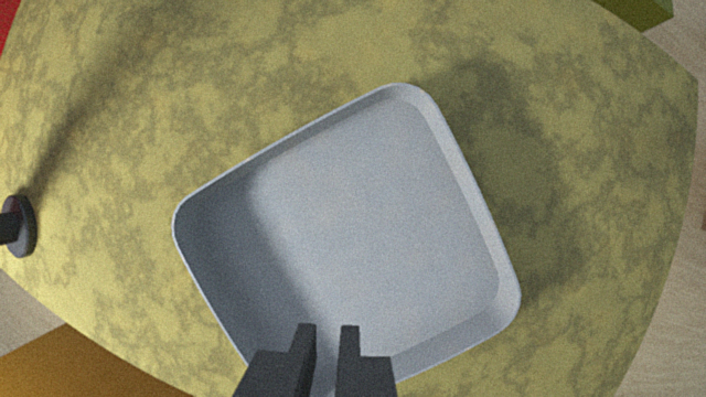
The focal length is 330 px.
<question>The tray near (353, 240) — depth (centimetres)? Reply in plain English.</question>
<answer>28.4 cm.</answer>
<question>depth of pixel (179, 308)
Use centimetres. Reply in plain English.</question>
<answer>The camera is 29.9 cm from pixel (179, 308).</answer>
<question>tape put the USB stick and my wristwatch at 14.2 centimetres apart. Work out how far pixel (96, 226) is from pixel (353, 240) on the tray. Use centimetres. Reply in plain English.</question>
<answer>Roughly 29.1 cm.</answer>
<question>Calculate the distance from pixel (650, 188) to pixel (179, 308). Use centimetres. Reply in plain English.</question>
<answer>Approximately 53.5 cm.</answer>
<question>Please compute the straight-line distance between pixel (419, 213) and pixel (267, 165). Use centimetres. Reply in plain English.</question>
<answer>My estimate is 13.8 cm.</answer>
